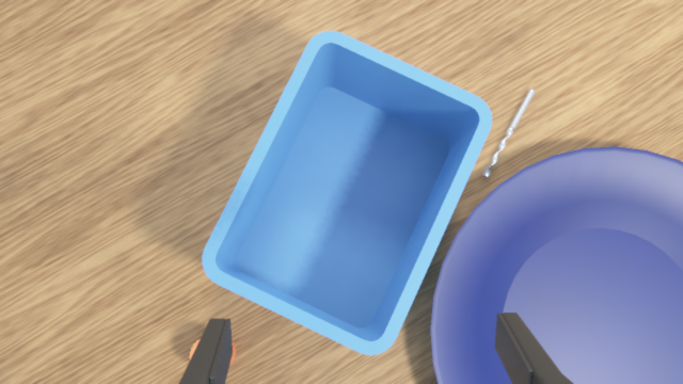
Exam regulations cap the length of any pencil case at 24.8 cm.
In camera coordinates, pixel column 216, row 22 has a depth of 38.9 cm.
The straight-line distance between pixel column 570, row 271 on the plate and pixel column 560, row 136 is 8.2 cm.
